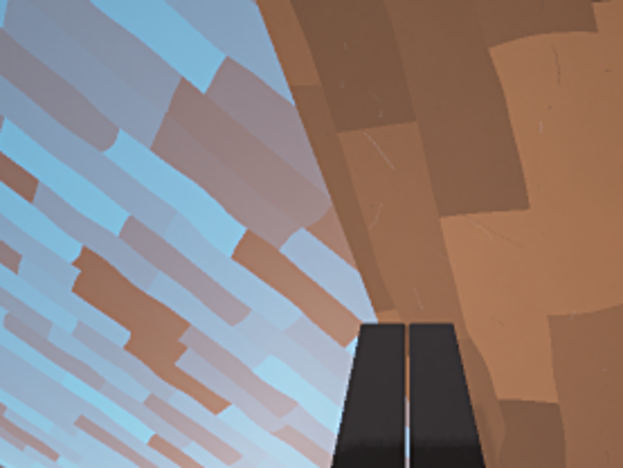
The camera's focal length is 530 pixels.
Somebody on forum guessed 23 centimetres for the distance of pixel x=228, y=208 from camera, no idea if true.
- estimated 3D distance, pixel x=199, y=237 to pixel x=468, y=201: 10.7 centimetres
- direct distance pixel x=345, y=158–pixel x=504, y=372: 9.7 centimetres
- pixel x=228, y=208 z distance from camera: 19.8 centimetres
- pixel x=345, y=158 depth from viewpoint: 16.5 centimetres
